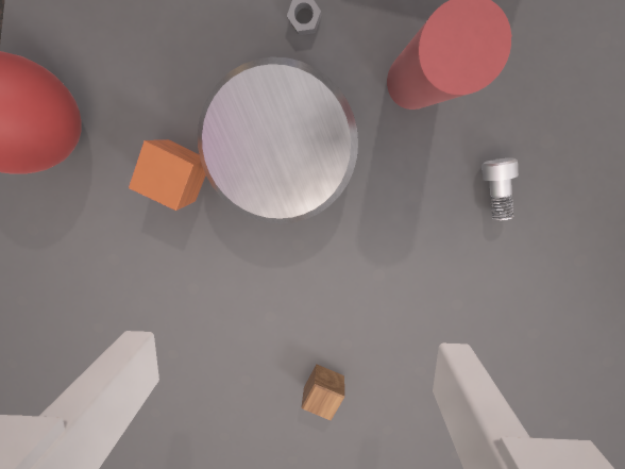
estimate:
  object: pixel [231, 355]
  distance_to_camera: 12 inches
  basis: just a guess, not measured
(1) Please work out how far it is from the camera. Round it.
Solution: 10 inches
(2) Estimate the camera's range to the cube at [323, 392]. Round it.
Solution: 9 inches
